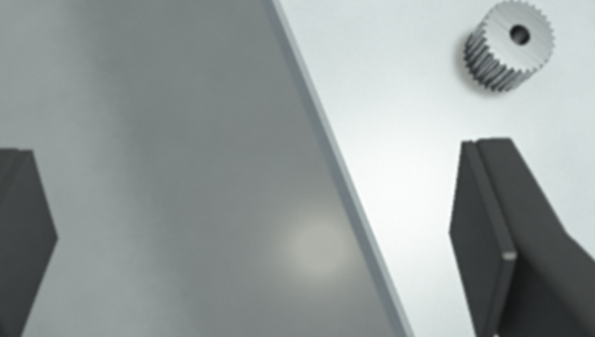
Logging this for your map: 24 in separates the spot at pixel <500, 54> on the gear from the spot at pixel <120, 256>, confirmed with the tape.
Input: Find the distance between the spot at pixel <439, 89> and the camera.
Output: 7.6 in
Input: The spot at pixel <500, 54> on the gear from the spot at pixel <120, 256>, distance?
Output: 24 in
